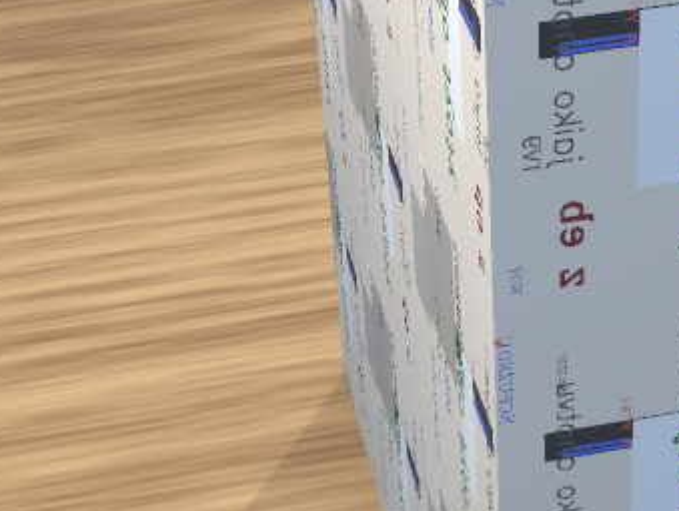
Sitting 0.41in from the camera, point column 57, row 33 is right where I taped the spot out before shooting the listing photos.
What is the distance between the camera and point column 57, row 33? Roughly 30in. The 0.41in figure must have the wrong number or unit.
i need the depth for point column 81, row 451 22.5in
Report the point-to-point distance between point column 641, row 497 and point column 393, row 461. 5.8in
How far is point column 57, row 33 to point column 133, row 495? 10.1in
